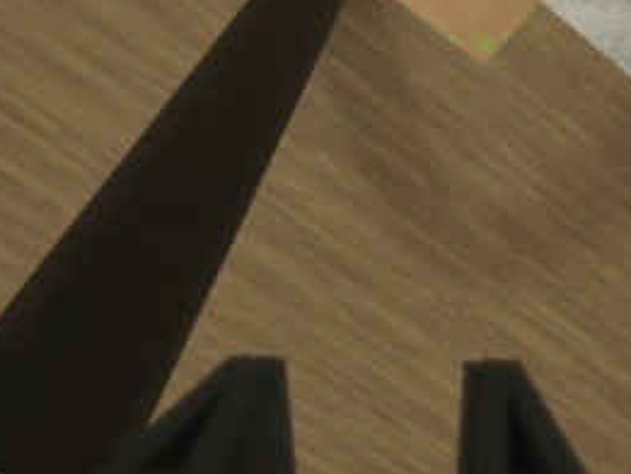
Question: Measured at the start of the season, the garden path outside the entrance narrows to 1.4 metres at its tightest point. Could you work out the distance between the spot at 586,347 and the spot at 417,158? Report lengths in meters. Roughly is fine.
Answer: ~0.4 metres

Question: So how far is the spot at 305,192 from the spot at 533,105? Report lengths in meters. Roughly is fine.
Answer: ~0.4 metres

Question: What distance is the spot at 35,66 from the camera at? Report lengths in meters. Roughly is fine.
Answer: ~1.3 metres

